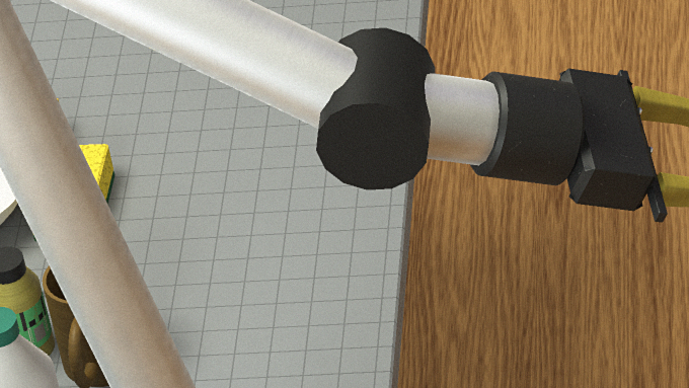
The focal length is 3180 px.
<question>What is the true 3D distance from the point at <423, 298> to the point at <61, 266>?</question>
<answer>Around 1.39 m.</answer>
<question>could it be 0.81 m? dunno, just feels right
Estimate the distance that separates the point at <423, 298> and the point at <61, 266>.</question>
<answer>Around 1.39 m.</answer>
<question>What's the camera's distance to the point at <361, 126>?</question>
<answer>Maybe 1.9 m.</answer>
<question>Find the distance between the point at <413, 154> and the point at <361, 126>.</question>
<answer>0.04 m</answer>
